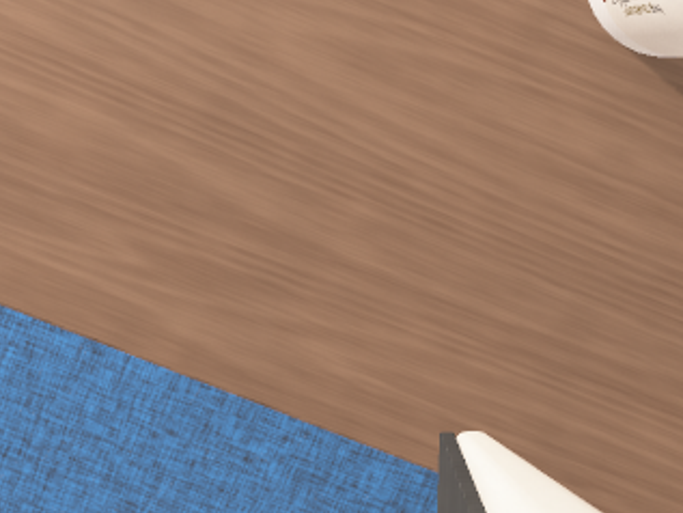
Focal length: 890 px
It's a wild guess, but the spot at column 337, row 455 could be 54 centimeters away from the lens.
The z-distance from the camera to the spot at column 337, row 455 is 131 centimeters.
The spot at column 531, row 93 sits 33.6 centimeters from the camera.
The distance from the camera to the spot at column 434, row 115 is 33.6 centimeters.
